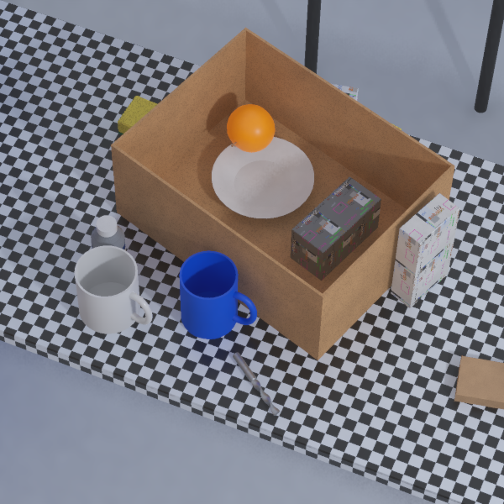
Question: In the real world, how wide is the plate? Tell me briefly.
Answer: The width across the plate works out to 0.15 meters.

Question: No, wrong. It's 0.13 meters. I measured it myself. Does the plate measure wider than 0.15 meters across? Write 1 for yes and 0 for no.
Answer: 0

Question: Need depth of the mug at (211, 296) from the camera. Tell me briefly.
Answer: Along the camera's viewing axis, the mug at (211, 296) is 2.27 meters out.

